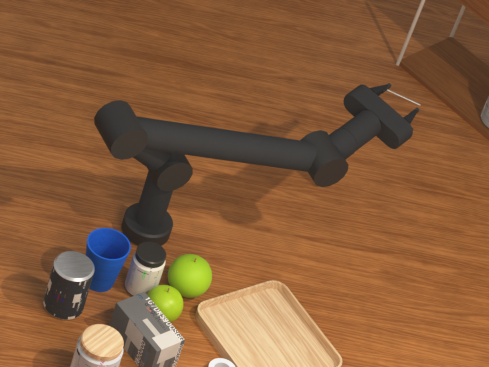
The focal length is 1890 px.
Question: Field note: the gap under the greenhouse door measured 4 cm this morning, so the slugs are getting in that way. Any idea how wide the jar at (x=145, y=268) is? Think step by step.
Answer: Depth ≈ 345.8 cm
Opposite edges: (130, 264), (161, 274)
Size in pixels = √((161 − 130)² + (274 − 264)²) = 33 px
Real size = depth × size in pixels ÷ focal length = 345.8 × 33 ÷ 1890 = 6.0 cm
